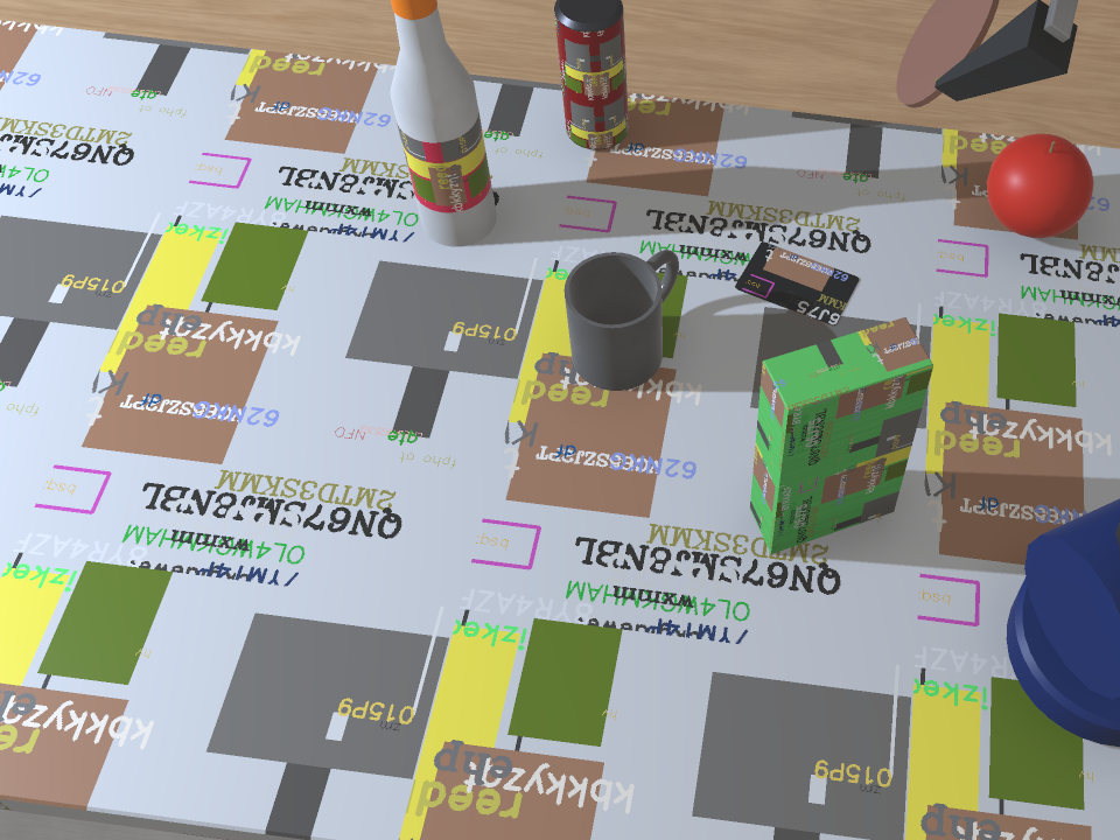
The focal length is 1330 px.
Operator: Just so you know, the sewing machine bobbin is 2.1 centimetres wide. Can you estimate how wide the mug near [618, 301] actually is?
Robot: It measures about 6.6 centimetres.
